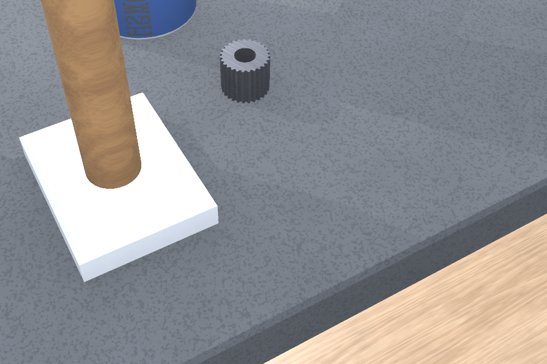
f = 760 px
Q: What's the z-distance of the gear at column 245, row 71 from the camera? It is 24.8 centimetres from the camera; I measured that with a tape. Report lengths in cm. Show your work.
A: Distance from the camera ≈ 24.8 cm (your figure)
No estimate is needed, so the answer is 24.8 cm.
